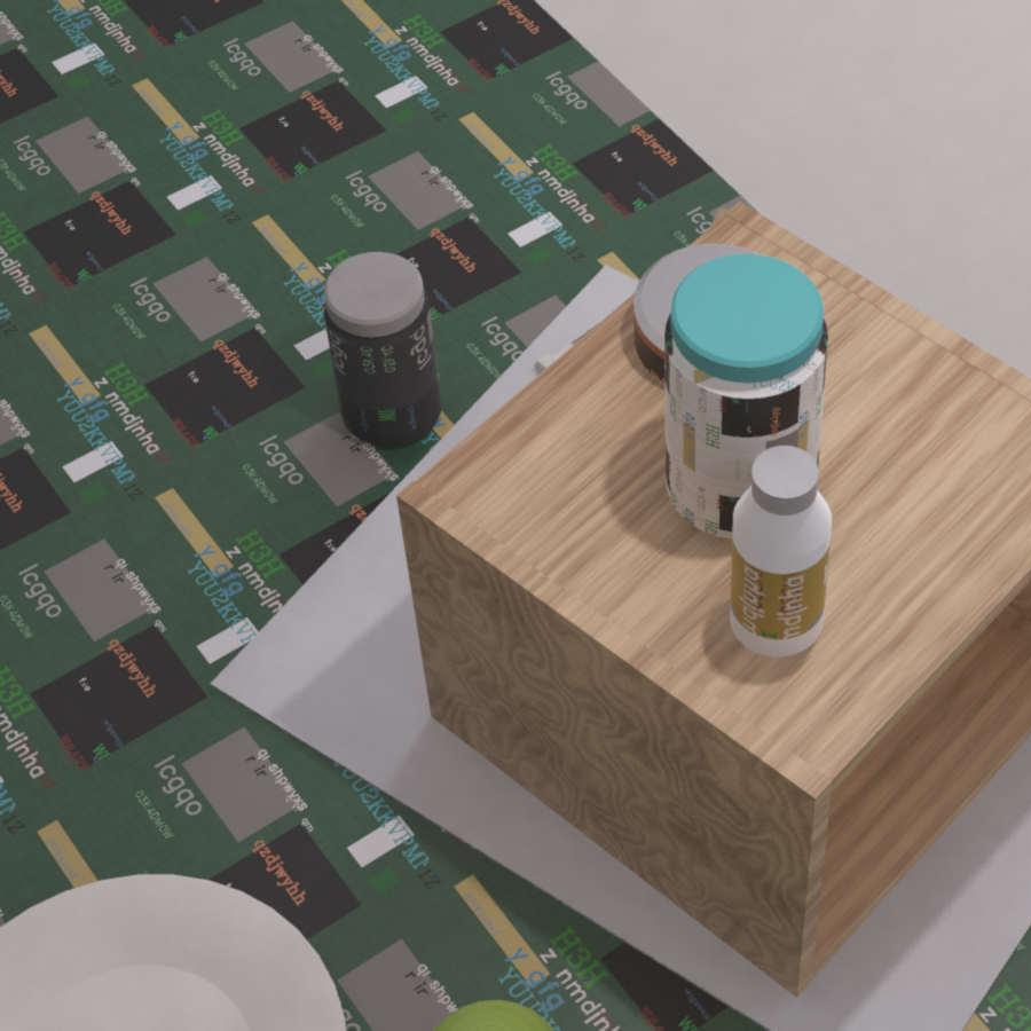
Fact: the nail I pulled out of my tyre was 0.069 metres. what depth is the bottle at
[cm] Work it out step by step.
Real size ≈ 4.4 cm
Edge pixels: (733, 549), (829, 552)
Size in the image = sqrt((829 - 733)^2 + (552 - 549)^2) = 96 px
Focal length ≈ 2350 px
Depth = focal length * real size / size in the image = 2350 * 4.4 / 96 = 107.7 cm
